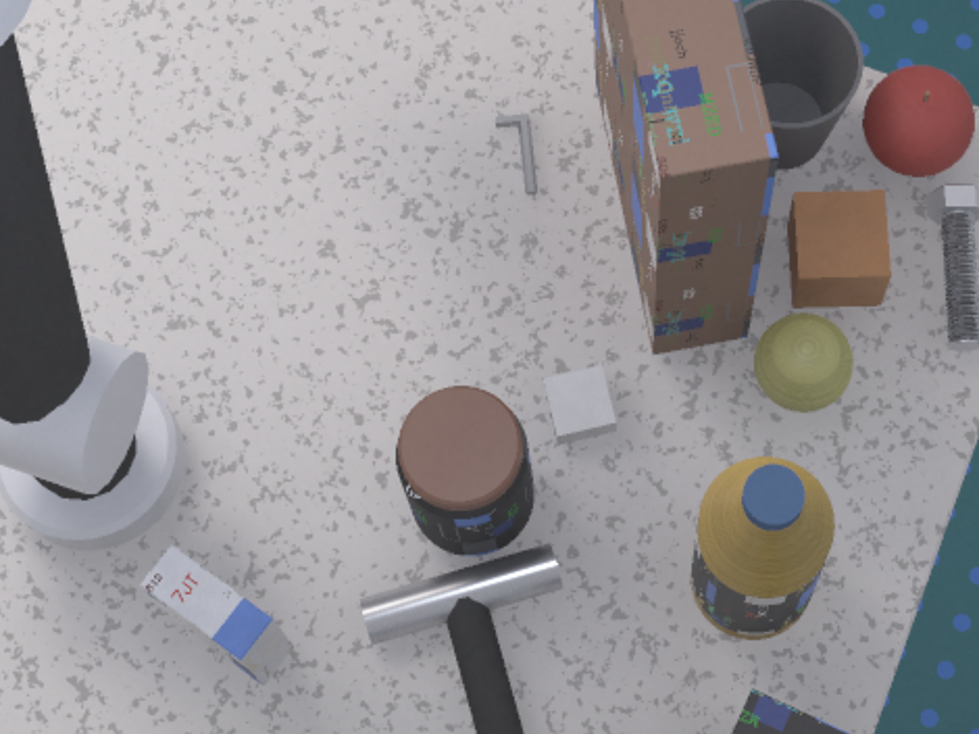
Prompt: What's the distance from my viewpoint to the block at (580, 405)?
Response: 50.2 inches

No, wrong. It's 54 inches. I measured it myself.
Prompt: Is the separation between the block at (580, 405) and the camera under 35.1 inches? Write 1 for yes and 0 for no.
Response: 0

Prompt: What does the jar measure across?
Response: 2.9 inches

